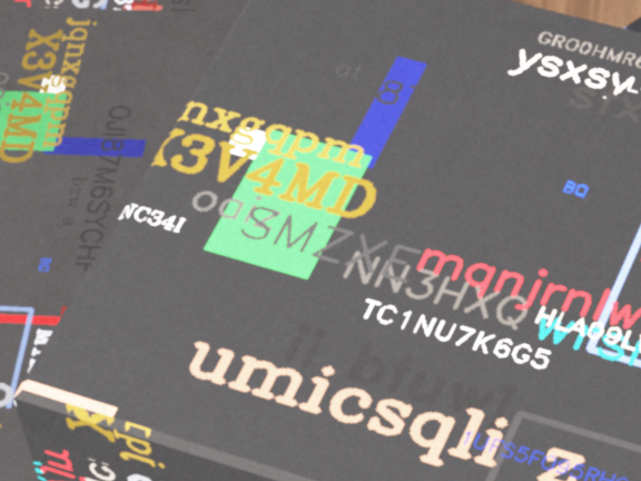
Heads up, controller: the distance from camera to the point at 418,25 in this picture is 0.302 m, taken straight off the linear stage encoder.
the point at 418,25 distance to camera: 0.302 m.
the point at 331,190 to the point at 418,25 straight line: 0.025 m.
